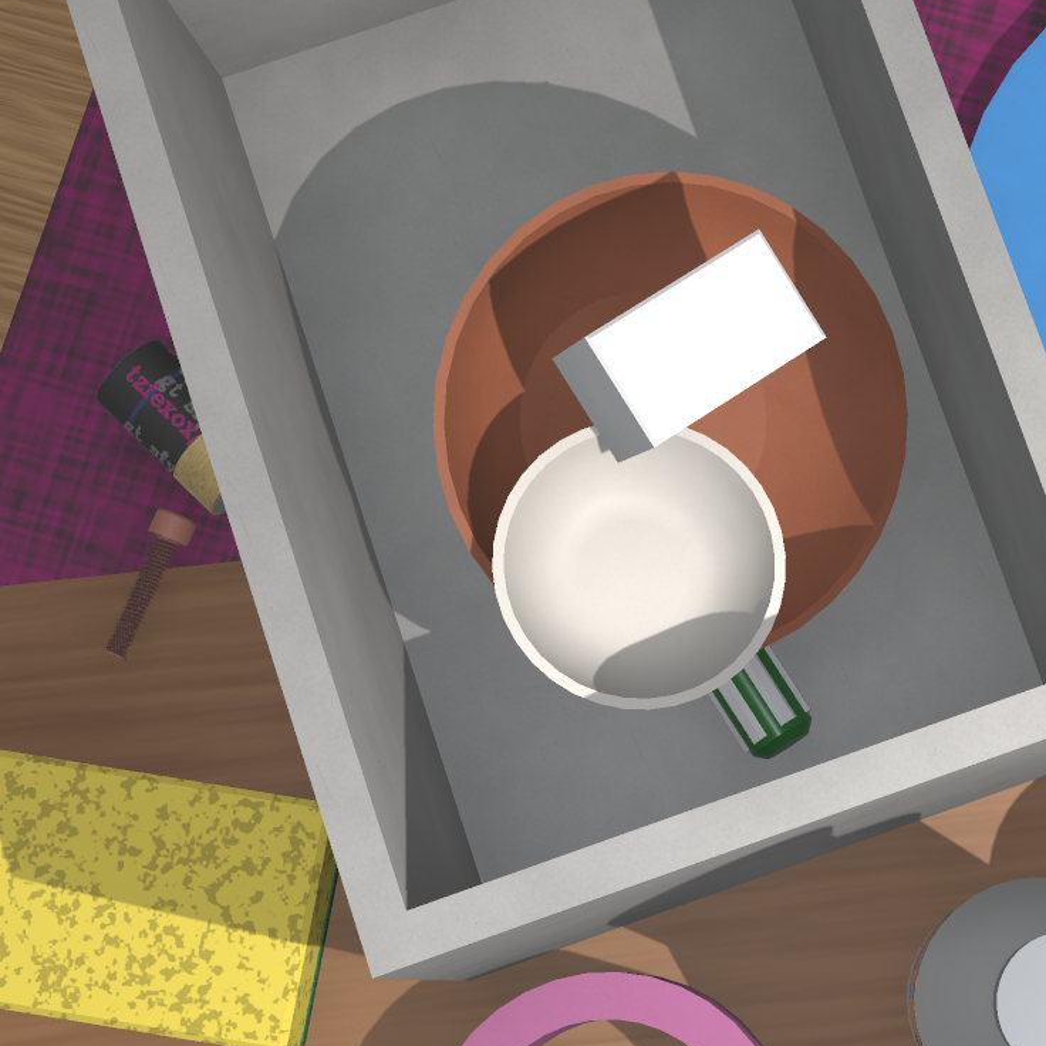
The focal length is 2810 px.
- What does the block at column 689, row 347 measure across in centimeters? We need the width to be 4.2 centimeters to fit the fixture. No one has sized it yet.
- ~3.4 centimeters.
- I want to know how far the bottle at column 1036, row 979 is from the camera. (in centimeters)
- ~59.6 centimeters.
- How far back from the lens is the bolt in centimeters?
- ~83.4 centimeters.
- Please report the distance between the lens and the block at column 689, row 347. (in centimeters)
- ~73 centimeters.
